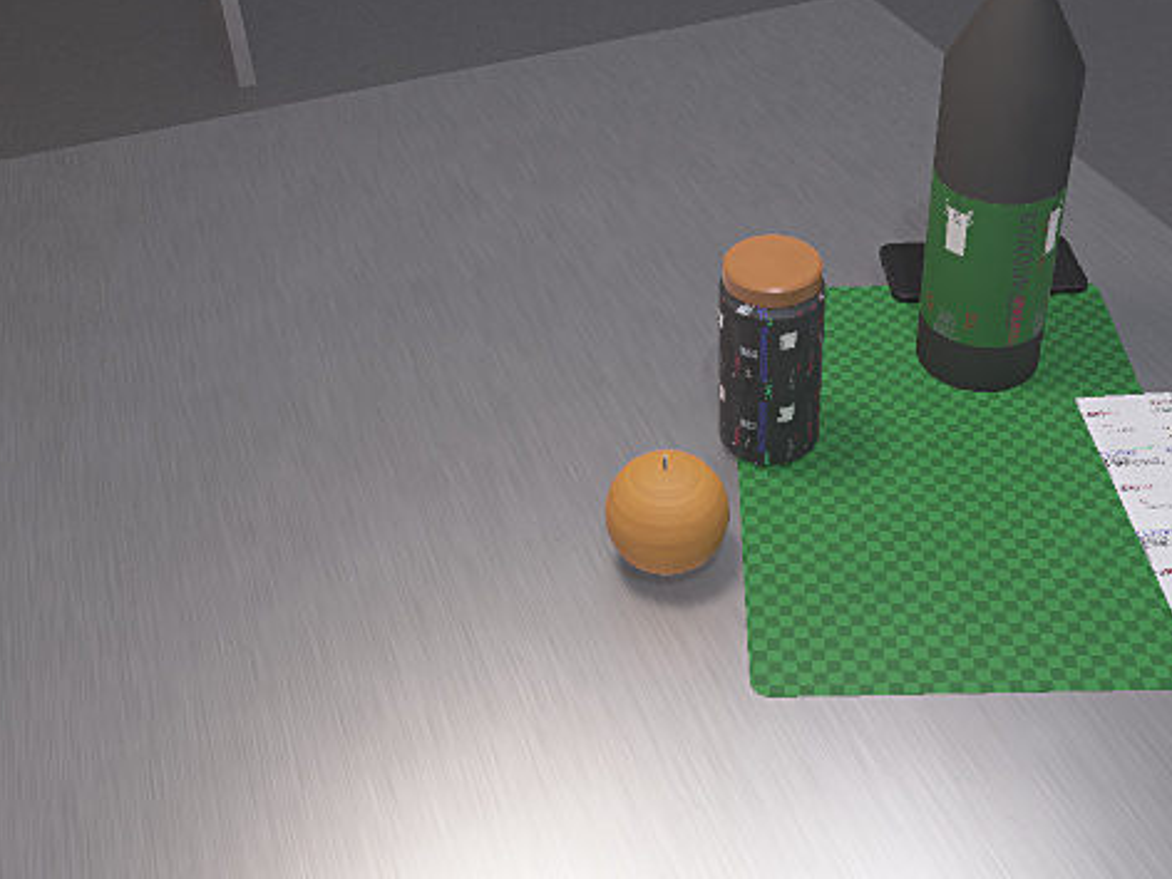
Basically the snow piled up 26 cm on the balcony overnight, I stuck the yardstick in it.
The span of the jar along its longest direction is 15 cm.
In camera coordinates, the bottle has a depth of 88 cm.
